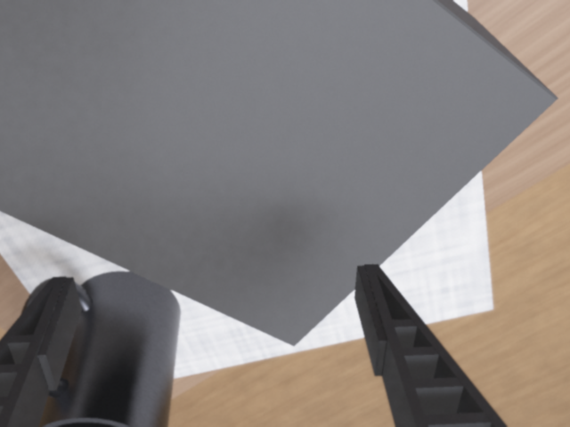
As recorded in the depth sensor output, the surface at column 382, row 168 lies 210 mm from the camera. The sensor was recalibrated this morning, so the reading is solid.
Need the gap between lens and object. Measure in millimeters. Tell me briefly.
You said it's 210 mm.
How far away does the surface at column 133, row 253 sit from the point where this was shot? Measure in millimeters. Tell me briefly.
The camera is 226 mm from the surface at column 133, row 253.
